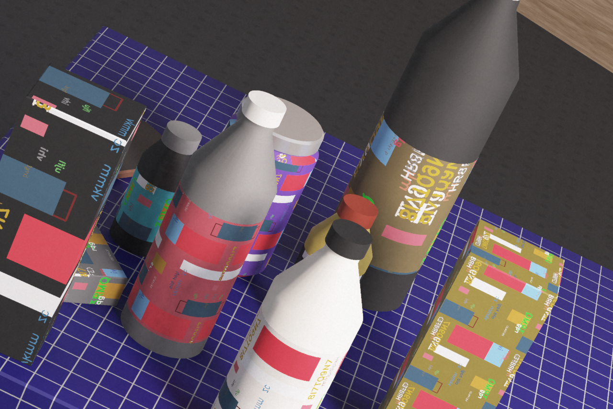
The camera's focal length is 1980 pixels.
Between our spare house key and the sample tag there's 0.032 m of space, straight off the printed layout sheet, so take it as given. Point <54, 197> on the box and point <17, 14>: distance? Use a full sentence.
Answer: The segment joining point <54, 197> on the box and point <17, 14> has a length of 2 m.
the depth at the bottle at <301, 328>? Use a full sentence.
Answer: The z-distance from the camera to the bottle at <301, 328> is 1.4 m.
